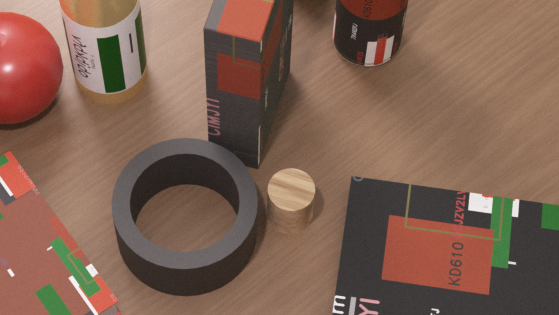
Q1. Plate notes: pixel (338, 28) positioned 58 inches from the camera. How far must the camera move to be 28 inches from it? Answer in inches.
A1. Going by the figure you gave, it's 30 inches.

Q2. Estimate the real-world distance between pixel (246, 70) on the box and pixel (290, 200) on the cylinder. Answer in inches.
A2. Straight line: 6 inches.

